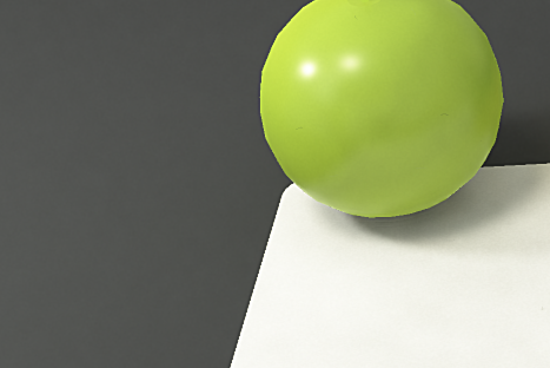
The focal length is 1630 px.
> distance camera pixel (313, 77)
21 inches
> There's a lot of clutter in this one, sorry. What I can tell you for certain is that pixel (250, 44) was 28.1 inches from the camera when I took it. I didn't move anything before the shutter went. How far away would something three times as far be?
84.3 inches
